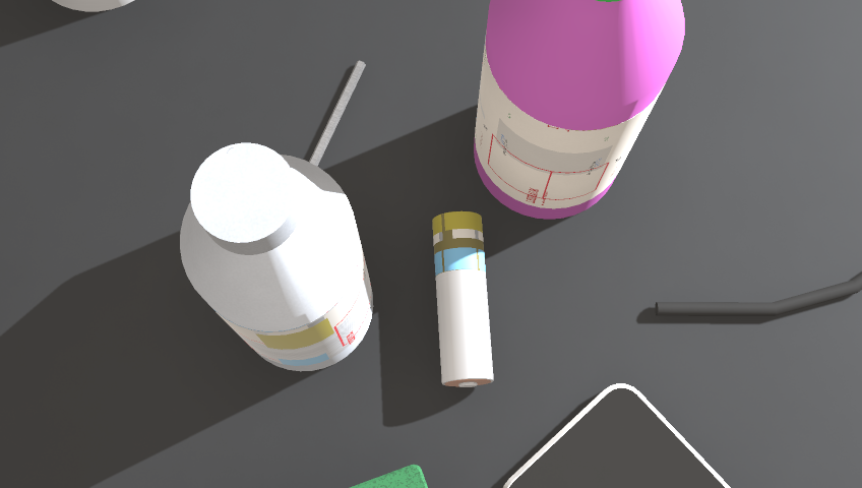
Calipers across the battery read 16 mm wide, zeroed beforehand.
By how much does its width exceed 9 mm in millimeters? Going by the figure you gave, it's 7 mm.
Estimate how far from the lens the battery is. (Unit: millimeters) The depth is 313 mm.
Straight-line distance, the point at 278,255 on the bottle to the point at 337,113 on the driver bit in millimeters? It comes to 124 mm.
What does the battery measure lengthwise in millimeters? 57 mm end to end.
